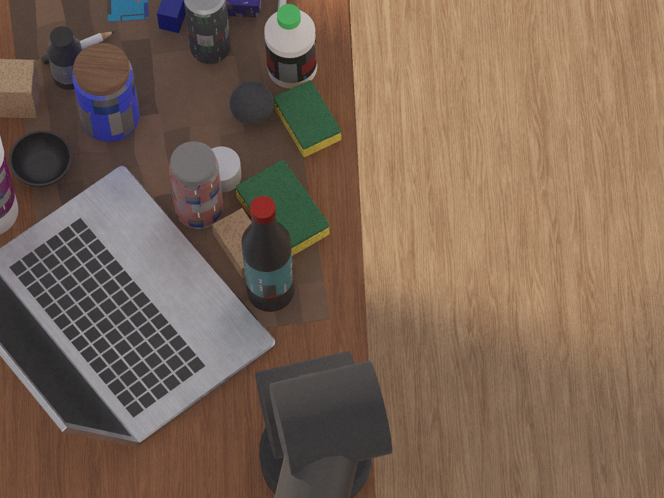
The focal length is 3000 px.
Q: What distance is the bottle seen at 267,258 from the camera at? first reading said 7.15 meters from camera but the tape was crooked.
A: 3.63 meters.
